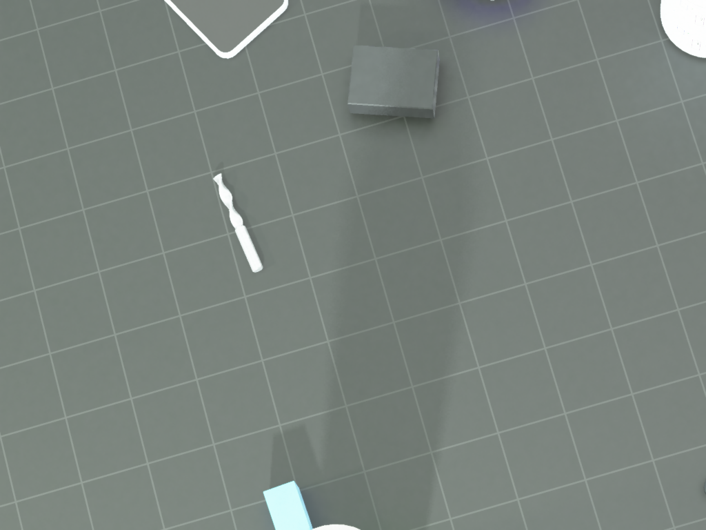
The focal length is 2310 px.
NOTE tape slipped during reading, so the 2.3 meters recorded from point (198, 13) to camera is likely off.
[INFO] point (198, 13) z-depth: 1.78 meters
